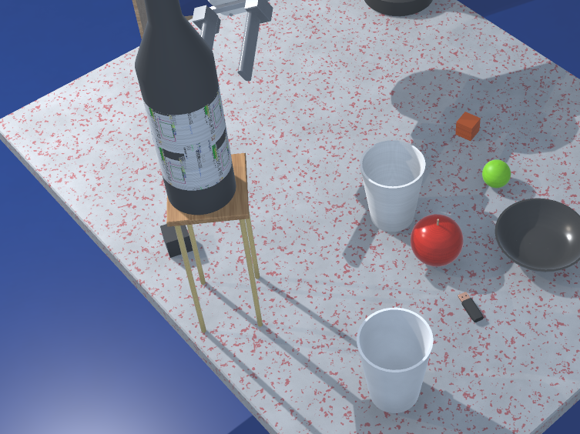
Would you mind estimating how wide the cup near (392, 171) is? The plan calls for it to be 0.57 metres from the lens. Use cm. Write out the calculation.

Depth ≈ 127.1 cm
Edge pixels: (363, 179), (419, 192)
Size in the image = √((419 - 363)² + (192 - 179)²) = 57 px
Focal length ≈ 990 px
True size = depth · size in the image / focal length = 127.1 · 57 / 990 = 7.3 cm
